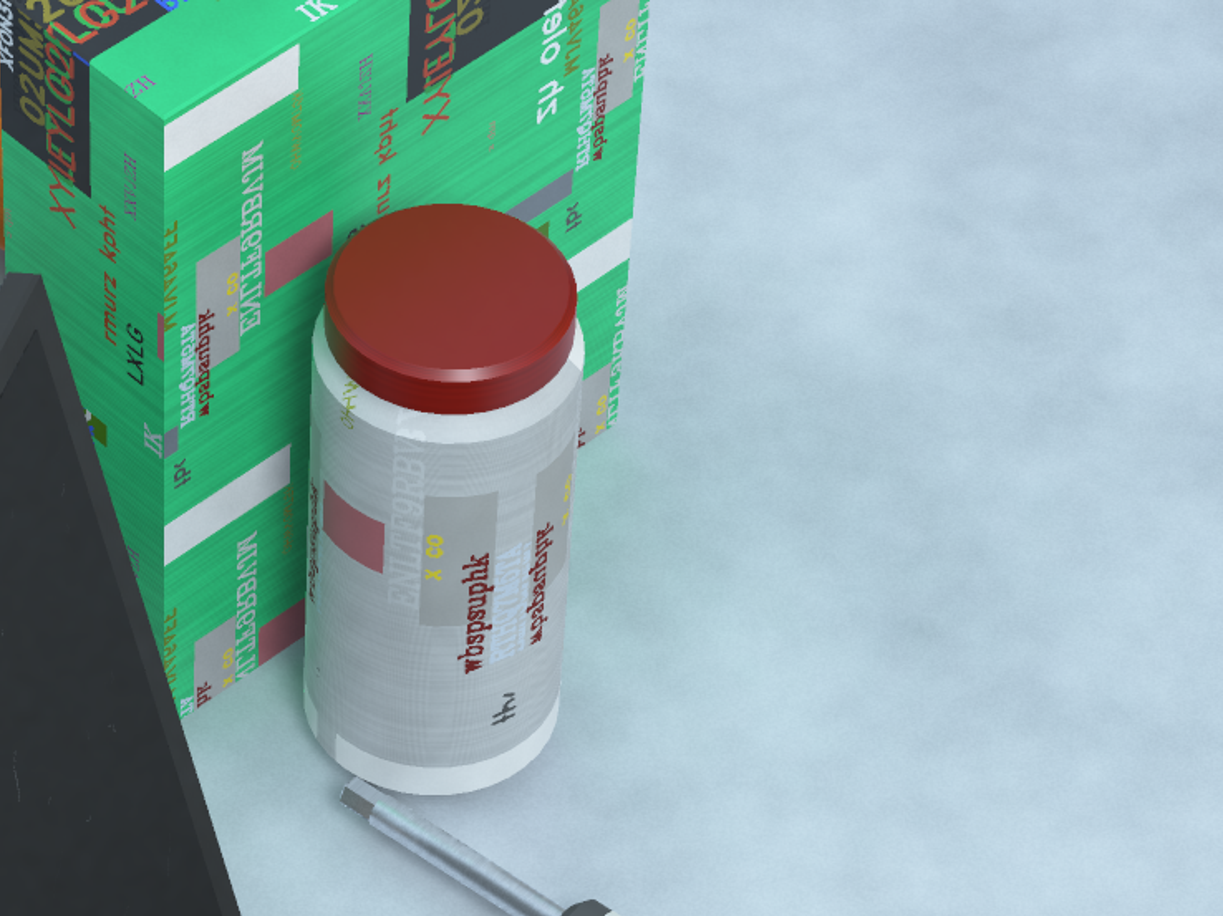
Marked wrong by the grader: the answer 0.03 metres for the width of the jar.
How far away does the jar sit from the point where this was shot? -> 1.44 metres.
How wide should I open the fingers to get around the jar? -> 0.06 metres.
